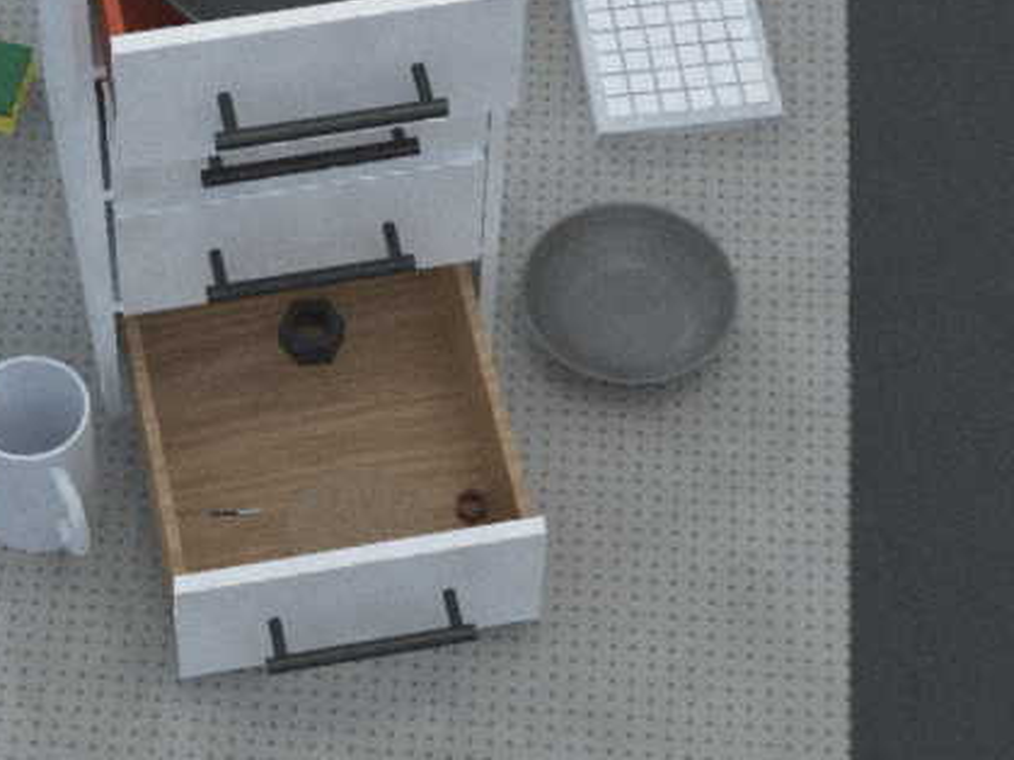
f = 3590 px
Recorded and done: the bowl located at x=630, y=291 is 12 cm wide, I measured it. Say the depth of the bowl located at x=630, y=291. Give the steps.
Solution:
True size ≈ 12.0 cm (as stated)
Opposite edges: (521, 292), (736, 292)
Size in the image = 736 - 521 = 215 px
Depth = focal length * true size / size in the image = 3590 * 12.0 / 215 = 200.4 cm
